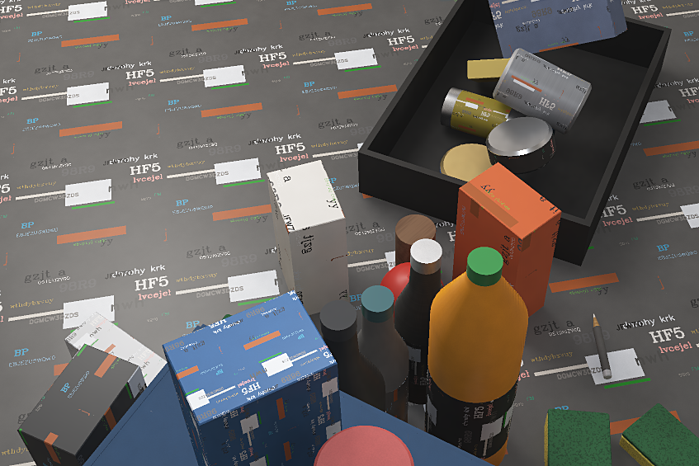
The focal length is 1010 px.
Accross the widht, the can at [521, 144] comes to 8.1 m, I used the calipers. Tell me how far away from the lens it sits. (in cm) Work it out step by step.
8.1 m can't be right, so I'll go by the picture.
Physical span: about 8.1 cm
Edge pixels: (489, 153), (553, 137)
Apparent span = sqrt((553 - 489)^2 + (153 - 137)^2) = 66 px
Distance = focal length * physical span / apparent span = 1010 * 8.1 / 66 = 124.0 cm
